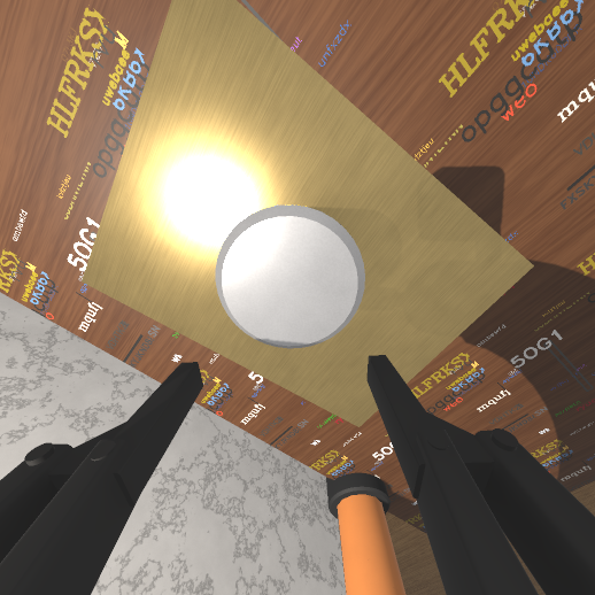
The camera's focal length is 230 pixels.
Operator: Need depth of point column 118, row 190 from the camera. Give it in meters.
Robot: 0.2 m or so.
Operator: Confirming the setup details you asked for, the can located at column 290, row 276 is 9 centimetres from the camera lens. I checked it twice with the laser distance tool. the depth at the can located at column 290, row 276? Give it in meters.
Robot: 0.09 m, as you mentioned.
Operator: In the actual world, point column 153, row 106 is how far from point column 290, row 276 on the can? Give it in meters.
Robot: I get 0.179 m.
